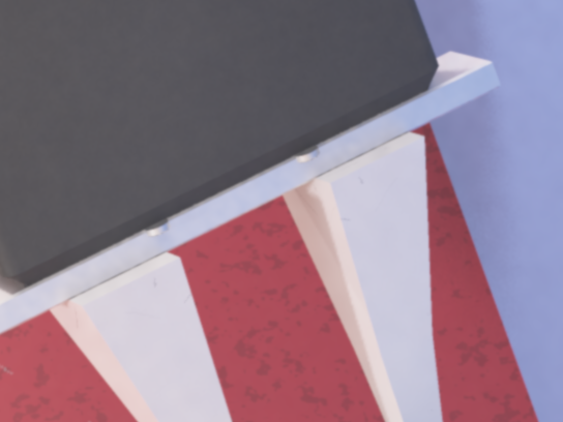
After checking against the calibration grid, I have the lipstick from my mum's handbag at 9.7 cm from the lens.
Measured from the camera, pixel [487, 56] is 104 cm away.
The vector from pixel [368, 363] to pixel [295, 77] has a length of 6.6 cm.
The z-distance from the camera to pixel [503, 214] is 104.9 cm.
